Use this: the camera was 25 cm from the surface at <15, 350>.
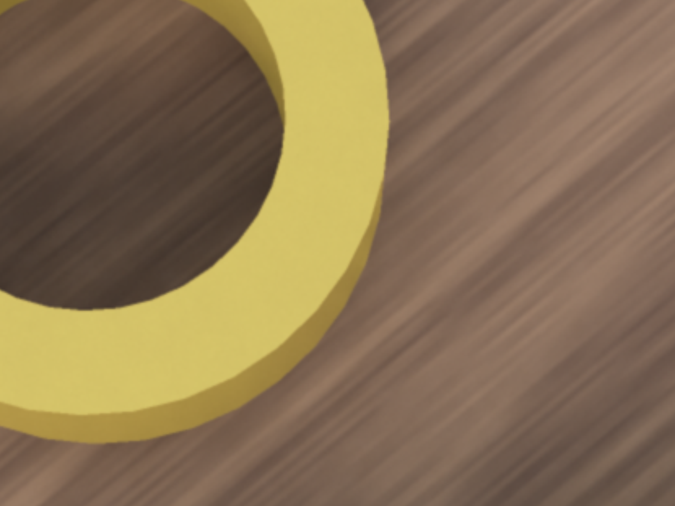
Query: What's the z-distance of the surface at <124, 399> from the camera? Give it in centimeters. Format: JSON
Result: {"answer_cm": 24.9}
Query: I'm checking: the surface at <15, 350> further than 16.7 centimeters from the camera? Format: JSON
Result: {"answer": true}
